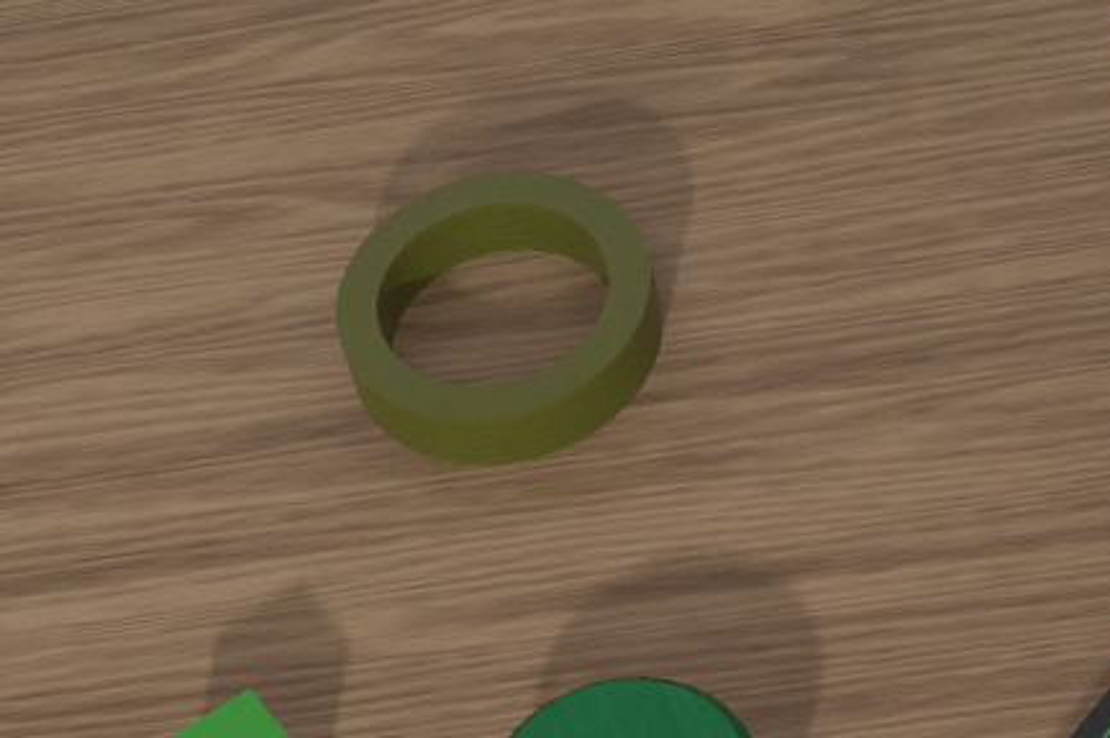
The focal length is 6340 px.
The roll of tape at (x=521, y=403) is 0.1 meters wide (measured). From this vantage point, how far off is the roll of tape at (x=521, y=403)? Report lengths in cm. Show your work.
True size = 10.0 cm (your figure)
Endpoints: (349, 368), (650, 268)
Size in pixels = √((650 - 349)² + (368 - 268)²) = 317 px
Depth = focal length × true size / size in pixels = 6340 × 10.0 / 317 = 200.0 cm
